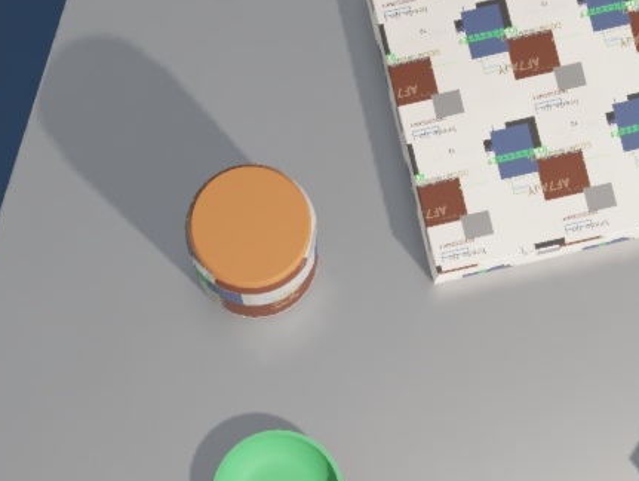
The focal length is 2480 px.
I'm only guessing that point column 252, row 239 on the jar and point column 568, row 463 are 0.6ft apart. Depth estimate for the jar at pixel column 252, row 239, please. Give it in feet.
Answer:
About 5.1ft from the camera.
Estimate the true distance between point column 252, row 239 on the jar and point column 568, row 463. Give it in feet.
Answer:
Around 0.9ft.
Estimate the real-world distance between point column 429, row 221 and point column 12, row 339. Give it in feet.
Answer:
Approximately 1ft.
